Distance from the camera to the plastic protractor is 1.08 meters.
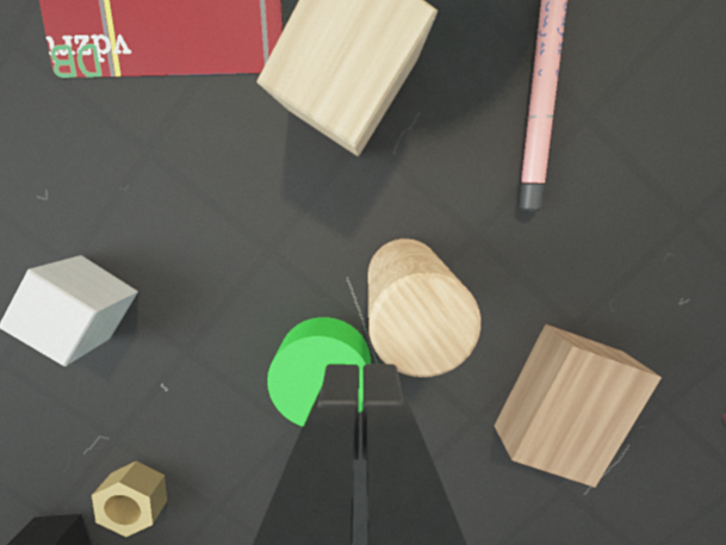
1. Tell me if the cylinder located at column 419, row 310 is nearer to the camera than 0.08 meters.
No
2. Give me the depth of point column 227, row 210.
It's roughly 0.15 meters from the lens.
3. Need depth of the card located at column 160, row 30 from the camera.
Approximately 0.14 meters.
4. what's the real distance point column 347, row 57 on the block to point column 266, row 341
0.12 meters
